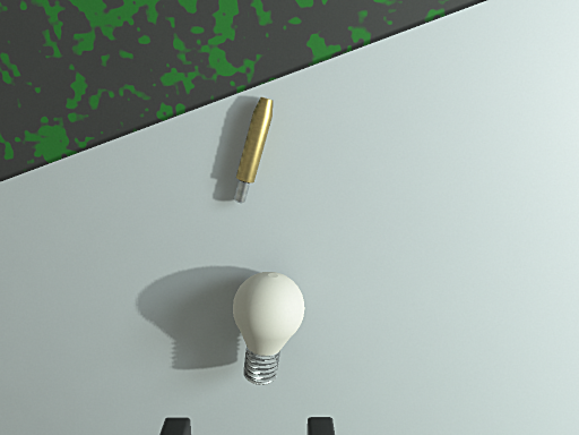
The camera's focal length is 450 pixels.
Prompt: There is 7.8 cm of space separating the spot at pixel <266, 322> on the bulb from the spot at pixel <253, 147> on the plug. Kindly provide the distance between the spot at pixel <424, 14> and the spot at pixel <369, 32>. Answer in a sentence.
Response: In the real scene, the spot at pixel <424, 14> and the spot at pixel <369, 32> are separated by 2.5 cm, point to point.

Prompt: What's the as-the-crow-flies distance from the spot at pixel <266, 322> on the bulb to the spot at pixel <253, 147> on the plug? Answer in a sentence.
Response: Taking depth into account, the spot at pixel <266, 322> on the bulb and the spot at pixel <253, 147> on the plug are 7.8 cm apart.

